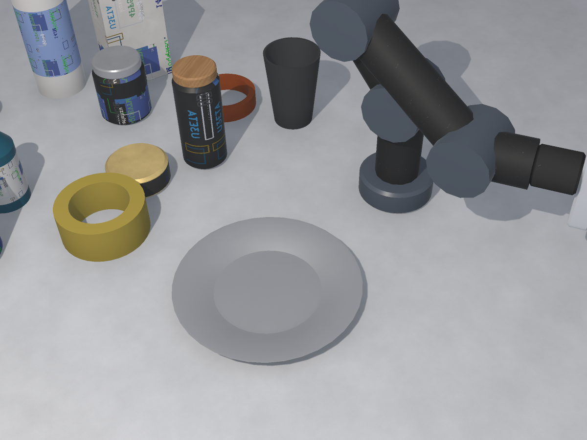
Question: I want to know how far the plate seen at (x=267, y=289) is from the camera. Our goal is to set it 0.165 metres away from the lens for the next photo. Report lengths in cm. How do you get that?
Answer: Real size ≈ 22.2 cm
Edges: (171, 289), (362, 289)
Apparent size = 362 - 171 = 191 px
Focal length ≈ 760 px
Distance = focal length × real size / apparent size = 760 × 22.2 / 191 = 88.3 cm
